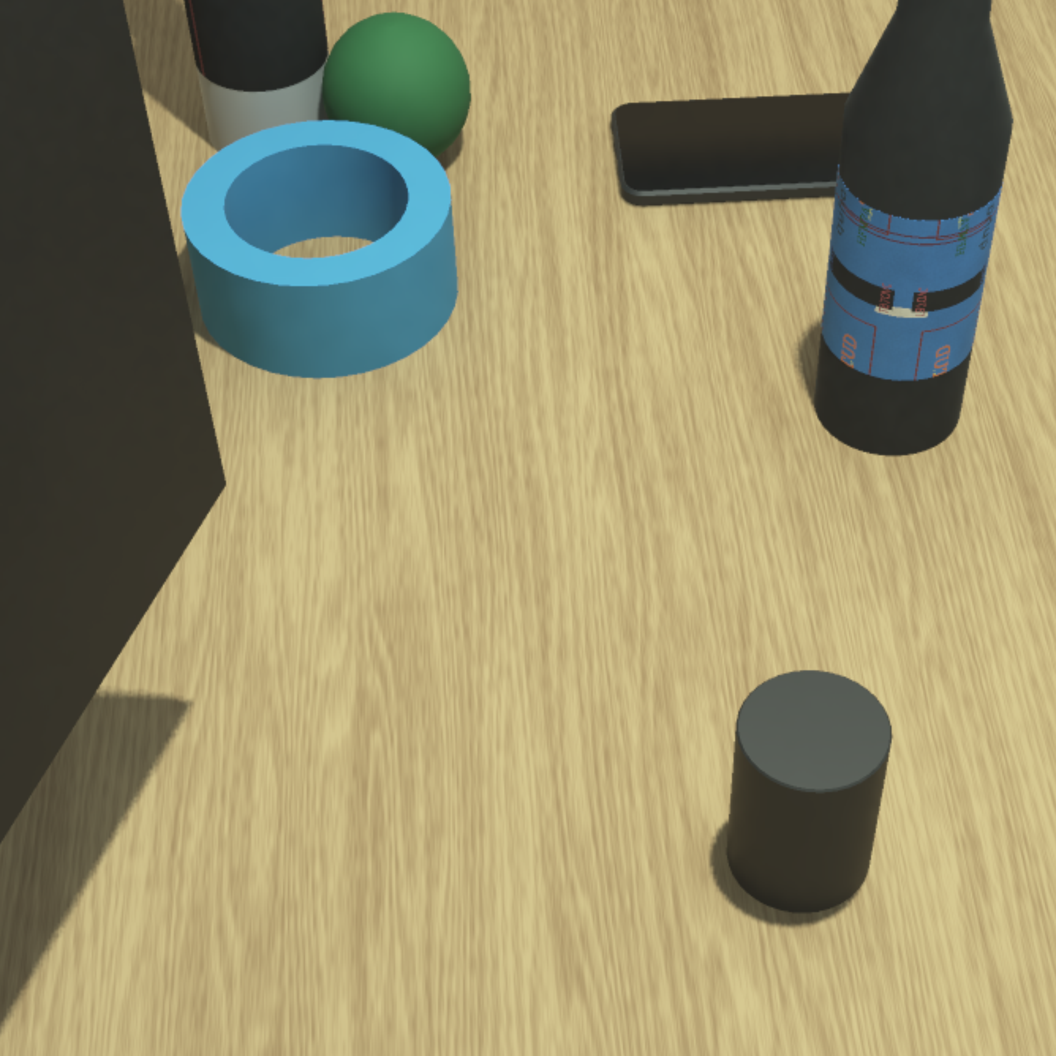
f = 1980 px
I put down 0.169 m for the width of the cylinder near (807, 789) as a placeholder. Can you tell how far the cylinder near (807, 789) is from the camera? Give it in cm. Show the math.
Actual size ≈ 4.7 cm
Edge pixels: (732, 785), (881, 797)
Size in pixels = sqrt((881 - 732)^2 + (797 - 785)^2) = 149 px
Depth = focal length * actual size / size in pixels = 1980 * 4.7 / 149 = 62.5 cm
